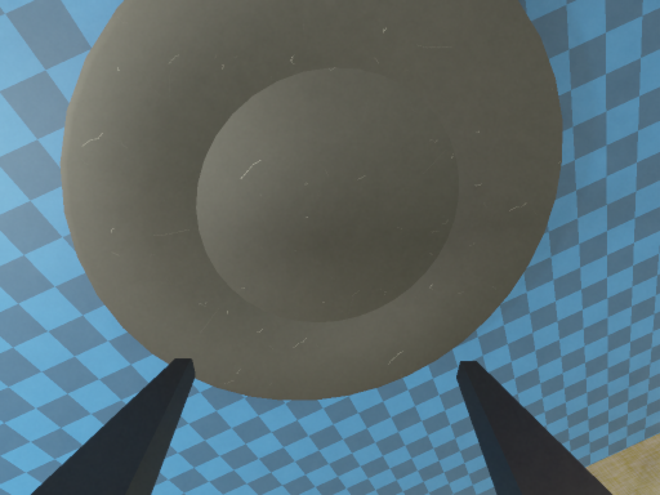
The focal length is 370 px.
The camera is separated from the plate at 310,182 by 20.6 centimetres.
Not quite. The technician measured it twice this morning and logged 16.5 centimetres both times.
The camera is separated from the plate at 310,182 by 16.5 centimetres.
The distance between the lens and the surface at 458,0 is 13.7 centimetres.
